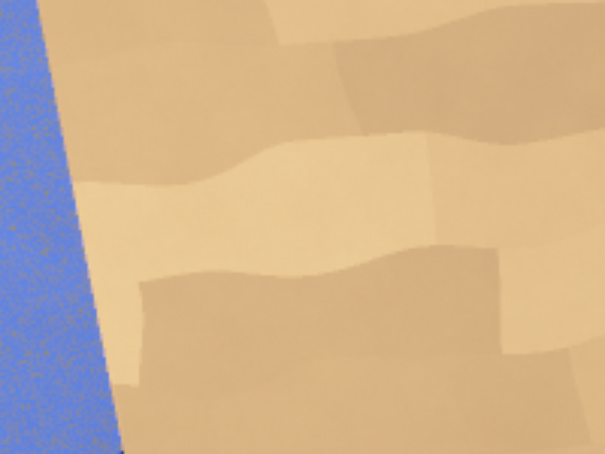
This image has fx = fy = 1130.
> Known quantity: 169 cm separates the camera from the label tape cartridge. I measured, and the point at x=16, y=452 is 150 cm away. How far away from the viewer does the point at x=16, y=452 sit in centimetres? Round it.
150 cm
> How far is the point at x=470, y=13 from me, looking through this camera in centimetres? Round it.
39 cm
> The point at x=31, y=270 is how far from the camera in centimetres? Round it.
146 cm
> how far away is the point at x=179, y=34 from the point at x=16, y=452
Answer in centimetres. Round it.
119 cm
